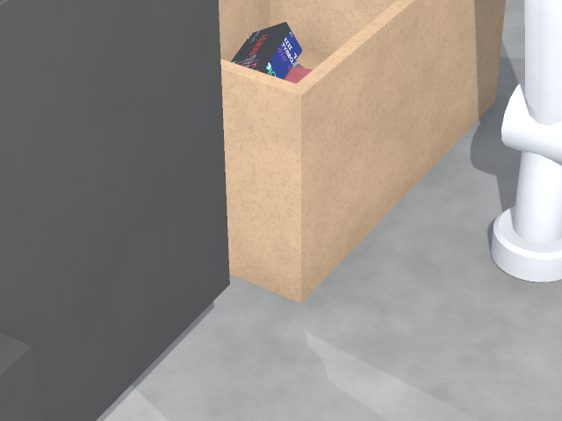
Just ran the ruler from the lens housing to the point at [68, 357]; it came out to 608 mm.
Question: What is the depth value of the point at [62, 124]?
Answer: 547 mm

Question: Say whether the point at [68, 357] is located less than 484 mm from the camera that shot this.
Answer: No

